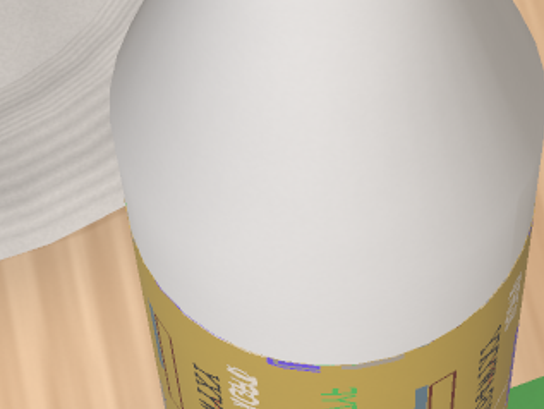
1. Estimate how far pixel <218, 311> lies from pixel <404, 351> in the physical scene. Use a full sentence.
The segment joining pixel <404, 351> and pixel <218, 311> has a length of 1.1 in.
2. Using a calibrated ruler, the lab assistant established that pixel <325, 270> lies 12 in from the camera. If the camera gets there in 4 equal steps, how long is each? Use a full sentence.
That comes to 3 in.
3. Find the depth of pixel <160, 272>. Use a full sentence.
The camera is separated from pixel <160, 272> by 12.9 in.
